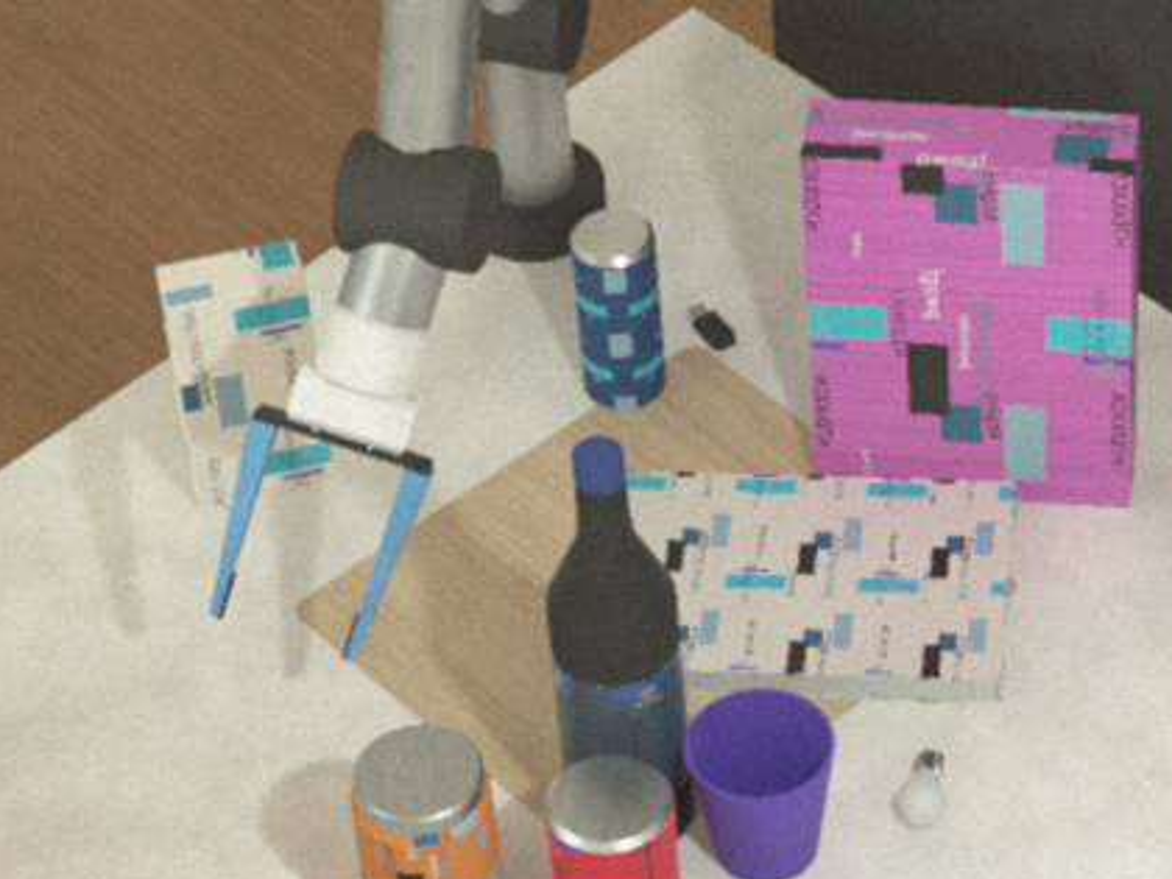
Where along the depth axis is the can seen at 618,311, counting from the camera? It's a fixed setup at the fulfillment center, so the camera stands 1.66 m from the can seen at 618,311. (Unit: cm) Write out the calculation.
Depth = 166.0 cm (your figure)
No estimate is needed, so the answer is 166.0 cm.
